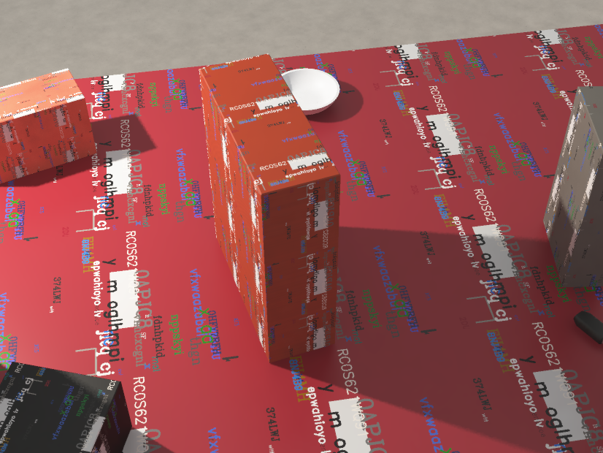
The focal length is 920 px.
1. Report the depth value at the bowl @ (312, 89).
1.09 m
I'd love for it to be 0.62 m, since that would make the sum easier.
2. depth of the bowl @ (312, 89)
1.09 m
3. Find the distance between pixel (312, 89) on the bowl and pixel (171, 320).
0.369 m
